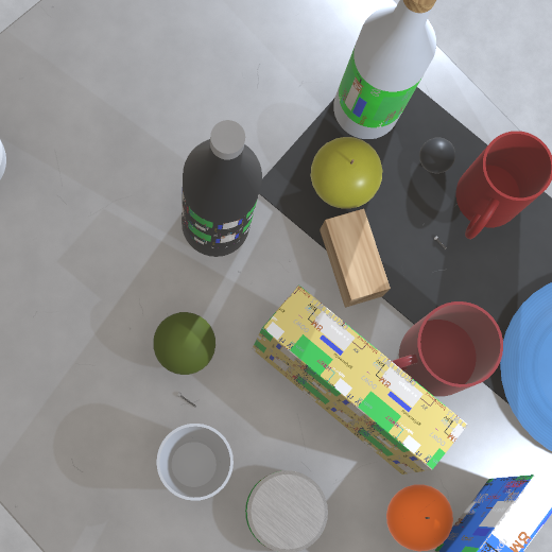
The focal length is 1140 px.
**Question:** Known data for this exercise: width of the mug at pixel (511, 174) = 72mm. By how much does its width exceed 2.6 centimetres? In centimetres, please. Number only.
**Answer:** 4.6

